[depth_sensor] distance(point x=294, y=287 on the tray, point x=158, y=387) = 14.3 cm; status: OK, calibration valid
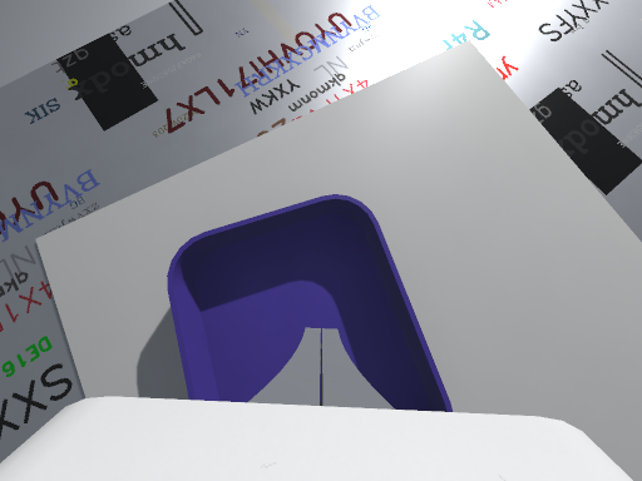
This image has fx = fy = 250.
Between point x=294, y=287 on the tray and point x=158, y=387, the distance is 14.3 cm.
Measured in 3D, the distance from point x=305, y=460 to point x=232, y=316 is 20.3 cm.
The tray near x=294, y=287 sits 23.8 cm from the camera.
